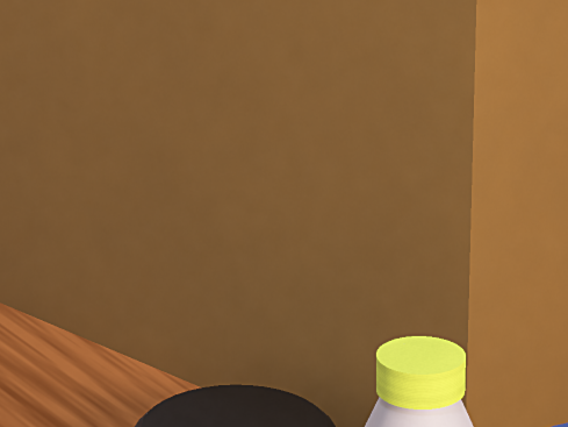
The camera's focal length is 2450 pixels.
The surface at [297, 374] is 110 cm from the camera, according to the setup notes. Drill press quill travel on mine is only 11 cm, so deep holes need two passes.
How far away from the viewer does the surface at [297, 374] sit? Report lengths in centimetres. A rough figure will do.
110 cm
